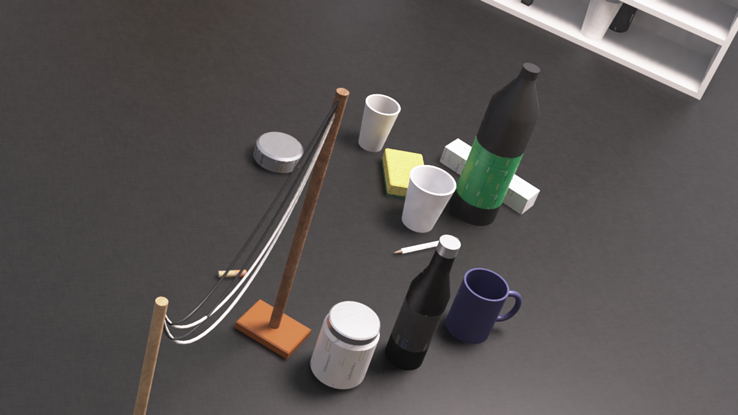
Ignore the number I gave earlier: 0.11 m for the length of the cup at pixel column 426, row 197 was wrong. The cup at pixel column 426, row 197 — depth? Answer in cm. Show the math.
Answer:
Real span: about 11.7 cm
Edges: (422, 232), (435, 166)
Span in the image = sqrt((435 - 422)^2 + (232 - 166)^2) = 67 px
Focal length: about 1050 px
Distance from the camera = focal length * real span / span in the image = 1050 * 11.7 / 67 = 183.4 cm
